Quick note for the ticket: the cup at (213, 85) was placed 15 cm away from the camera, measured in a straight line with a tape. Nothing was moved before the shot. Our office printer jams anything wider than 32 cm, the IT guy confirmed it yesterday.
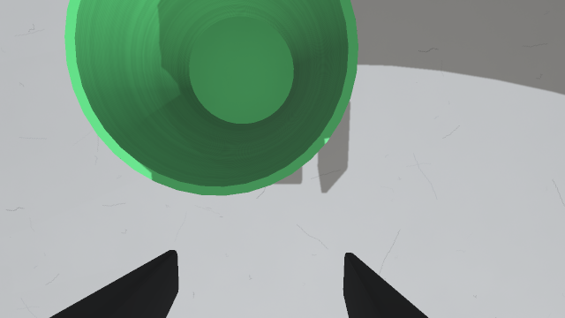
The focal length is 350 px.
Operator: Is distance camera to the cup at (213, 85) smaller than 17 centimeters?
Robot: yes
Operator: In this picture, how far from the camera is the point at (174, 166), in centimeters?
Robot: 9.6 centimeters
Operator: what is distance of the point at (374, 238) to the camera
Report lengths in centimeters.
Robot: 16.7 centimeters
